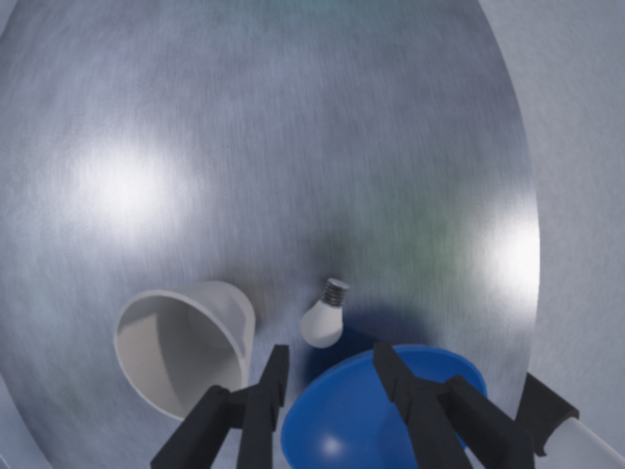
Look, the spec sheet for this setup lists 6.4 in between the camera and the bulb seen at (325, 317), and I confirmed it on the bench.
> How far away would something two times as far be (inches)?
12.8
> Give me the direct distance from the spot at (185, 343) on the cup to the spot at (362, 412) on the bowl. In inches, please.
5.8
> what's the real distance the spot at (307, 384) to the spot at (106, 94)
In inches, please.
12.1
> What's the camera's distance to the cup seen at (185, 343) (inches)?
6.7
